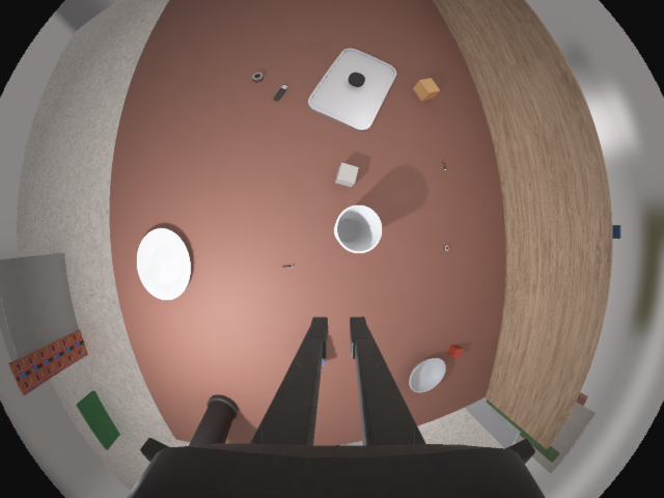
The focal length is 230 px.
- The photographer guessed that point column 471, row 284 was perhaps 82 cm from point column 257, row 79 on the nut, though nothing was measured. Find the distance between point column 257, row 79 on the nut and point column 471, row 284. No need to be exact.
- Approx. 78 cm.
